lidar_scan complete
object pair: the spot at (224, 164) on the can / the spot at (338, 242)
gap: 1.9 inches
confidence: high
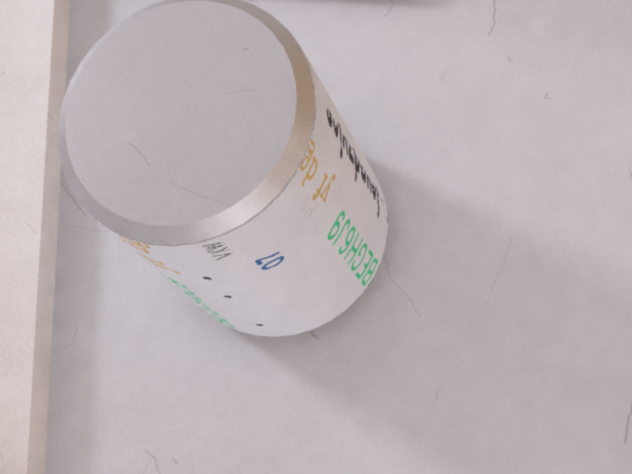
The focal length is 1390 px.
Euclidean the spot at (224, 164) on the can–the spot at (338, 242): 1.9 inches.
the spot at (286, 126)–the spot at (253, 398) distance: 3.9 inches.
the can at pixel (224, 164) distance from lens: 11.2 inches.
